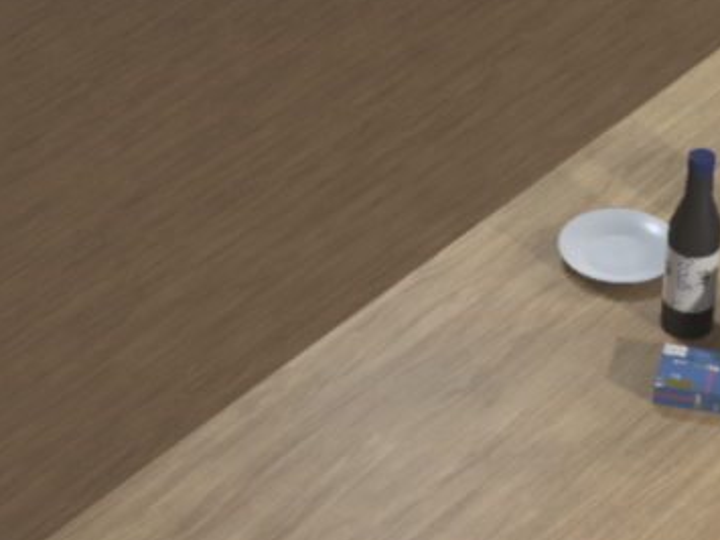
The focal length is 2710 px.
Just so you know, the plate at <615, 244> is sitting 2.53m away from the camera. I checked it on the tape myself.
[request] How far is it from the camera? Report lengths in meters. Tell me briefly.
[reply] The depth is 2.53m.
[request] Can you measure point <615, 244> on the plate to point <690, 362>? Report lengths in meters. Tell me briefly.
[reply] It comes to 0.2m.
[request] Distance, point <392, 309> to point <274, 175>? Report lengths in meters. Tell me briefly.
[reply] Straight line: 1.36m.
